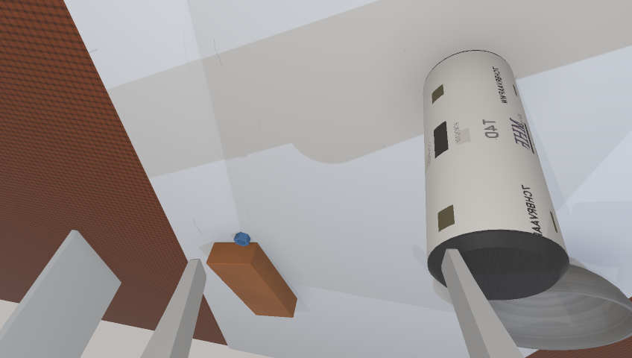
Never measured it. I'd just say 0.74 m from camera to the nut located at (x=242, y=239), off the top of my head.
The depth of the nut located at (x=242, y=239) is 0.423 m.
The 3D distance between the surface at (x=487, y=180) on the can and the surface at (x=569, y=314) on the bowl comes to 0.353 m.
